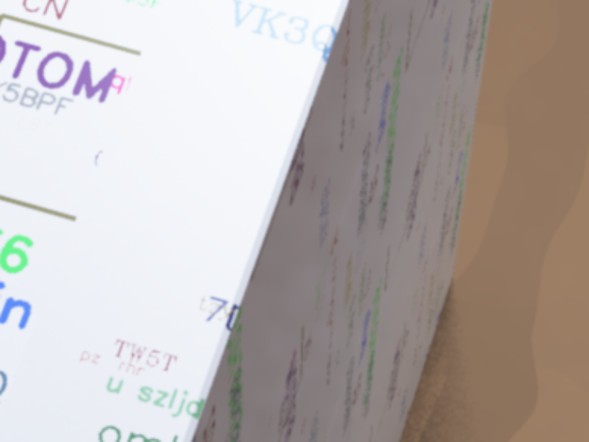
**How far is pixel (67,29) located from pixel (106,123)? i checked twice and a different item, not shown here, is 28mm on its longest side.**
14mm

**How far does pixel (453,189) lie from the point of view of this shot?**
610mm

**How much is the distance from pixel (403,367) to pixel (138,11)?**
269mm

